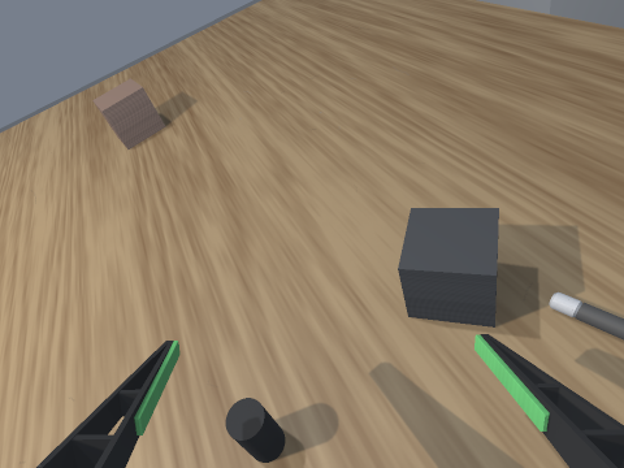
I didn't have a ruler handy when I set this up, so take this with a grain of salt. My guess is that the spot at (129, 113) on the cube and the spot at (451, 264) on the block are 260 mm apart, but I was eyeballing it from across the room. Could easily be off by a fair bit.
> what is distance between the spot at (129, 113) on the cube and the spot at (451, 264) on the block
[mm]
363 mm
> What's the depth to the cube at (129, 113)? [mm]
412 mm
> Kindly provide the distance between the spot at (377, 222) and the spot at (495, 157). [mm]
83 mm
